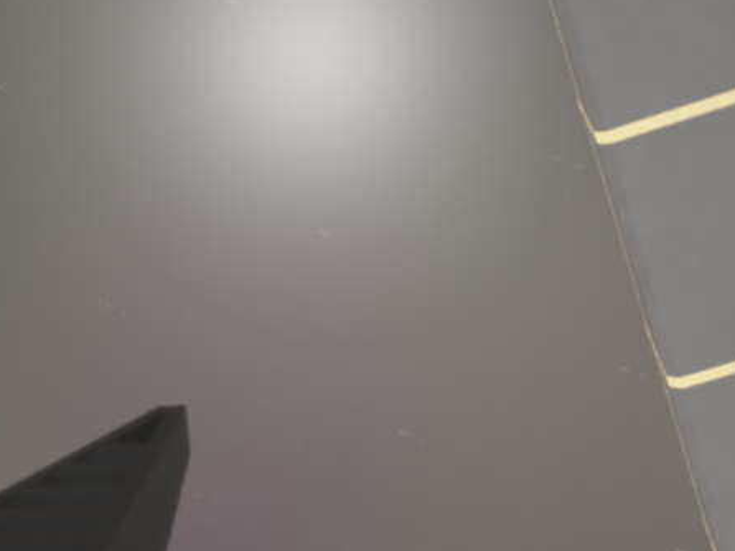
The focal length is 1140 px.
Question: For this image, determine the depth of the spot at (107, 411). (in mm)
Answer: approx. 1245 mm

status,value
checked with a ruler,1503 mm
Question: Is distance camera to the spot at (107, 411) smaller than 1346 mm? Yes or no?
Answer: no

